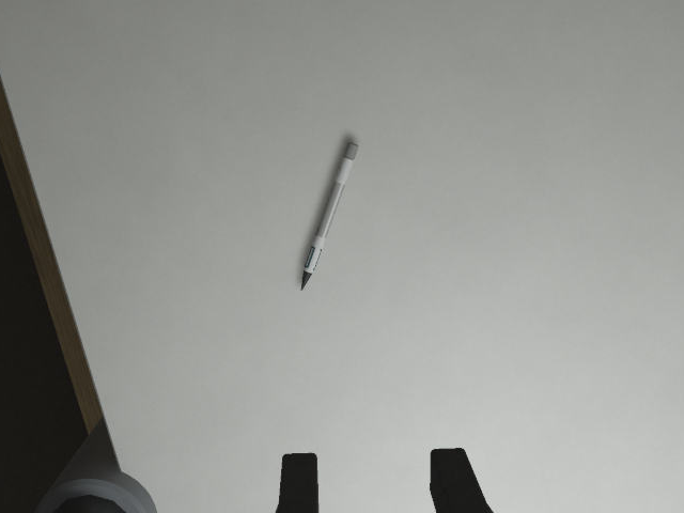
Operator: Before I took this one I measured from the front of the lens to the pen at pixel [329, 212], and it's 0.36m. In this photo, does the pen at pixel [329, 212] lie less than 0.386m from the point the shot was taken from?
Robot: yes
